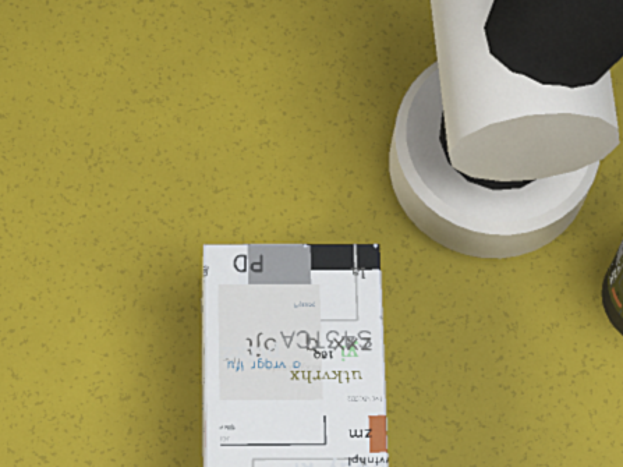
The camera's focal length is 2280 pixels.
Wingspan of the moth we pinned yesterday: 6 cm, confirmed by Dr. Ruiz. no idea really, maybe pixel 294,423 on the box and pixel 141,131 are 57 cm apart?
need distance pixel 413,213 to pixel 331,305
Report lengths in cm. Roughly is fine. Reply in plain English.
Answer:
9 cm or so.
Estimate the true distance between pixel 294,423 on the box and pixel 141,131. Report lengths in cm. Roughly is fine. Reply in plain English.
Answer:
It's about 17 cm.
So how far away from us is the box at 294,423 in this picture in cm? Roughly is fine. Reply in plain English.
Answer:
It's roughly 85 cm from the lens.
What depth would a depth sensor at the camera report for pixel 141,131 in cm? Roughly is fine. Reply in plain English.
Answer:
Roughly 96 cm.
